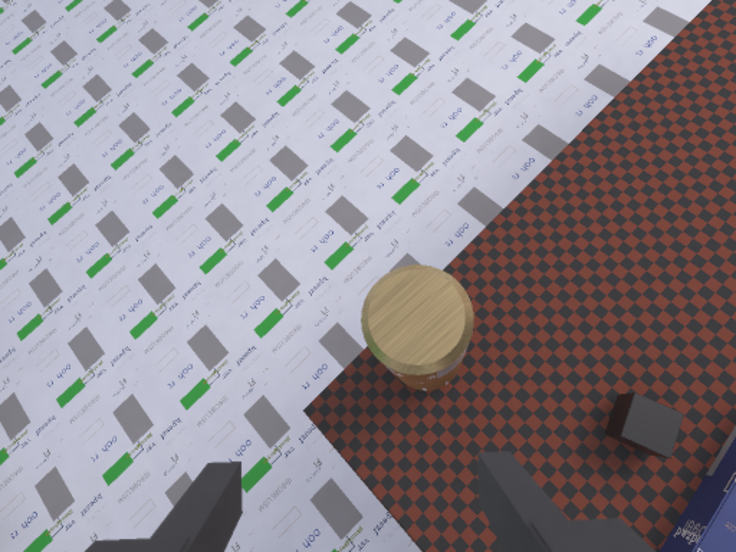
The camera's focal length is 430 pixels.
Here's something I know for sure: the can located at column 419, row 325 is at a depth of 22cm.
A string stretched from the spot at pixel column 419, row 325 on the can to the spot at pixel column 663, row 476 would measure 24cm.
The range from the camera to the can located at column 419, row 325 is 22cm.
